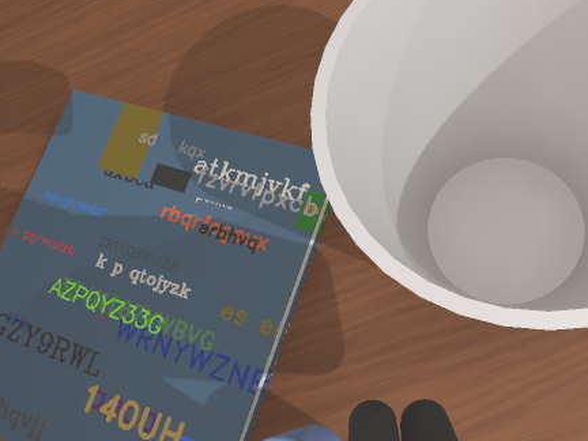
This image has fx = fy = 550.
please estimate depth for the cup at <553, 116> Around 161mm.
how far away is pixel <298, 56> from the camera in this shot Around 235mm.
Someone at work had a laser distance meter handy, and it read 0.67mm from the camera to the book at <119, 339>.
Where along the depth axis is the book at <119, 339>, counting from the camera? That 0.67mm doesn't fit this picture. I'd estimate 214mm.
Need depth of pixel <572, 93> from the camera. Approximately 148mm.
